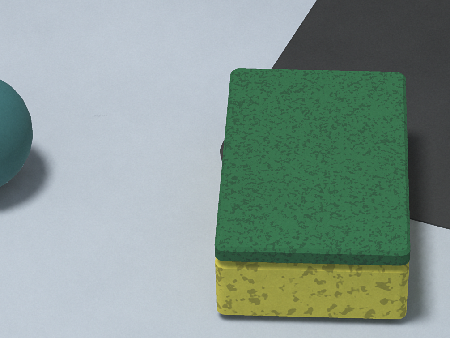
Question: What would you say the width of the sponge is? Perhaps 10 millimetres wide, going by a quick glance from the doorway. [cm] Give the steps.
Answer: Depth ≈ 55.0 cm
Endpoints: (220, 191), (408, 195)
Apparent size = √((408 − 220)² + (195 − 191)²) = 188 px
Focal length ≈ 1800 px
Physical size = depth × apparent size / focal length = 55.0 × 188 / 1800 = 5.7 cm
